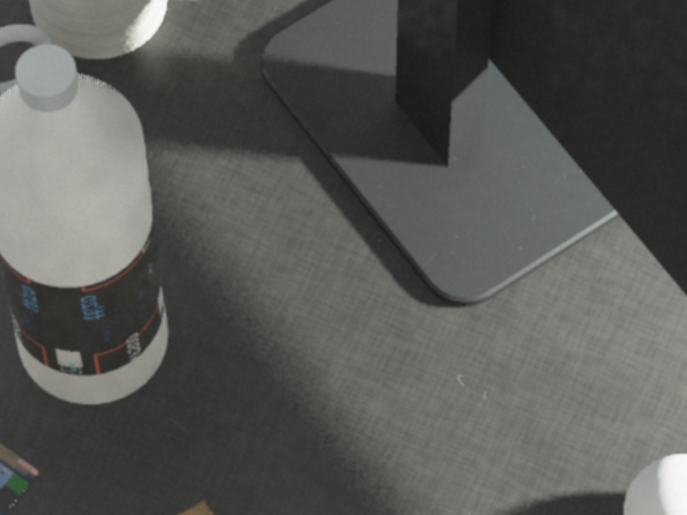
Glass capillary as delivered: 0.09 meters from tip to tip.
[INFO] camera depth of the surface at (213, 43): 1.9 meters
